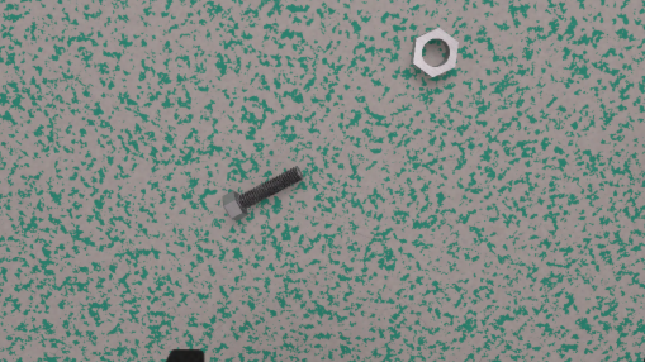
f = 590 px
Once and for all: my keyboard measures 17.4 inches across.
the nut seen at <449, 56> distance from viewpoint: 10.6 inches
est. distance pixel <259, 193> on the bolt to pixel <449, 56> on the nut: 4.3 inches
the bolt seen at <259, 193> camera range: 11.2 inches
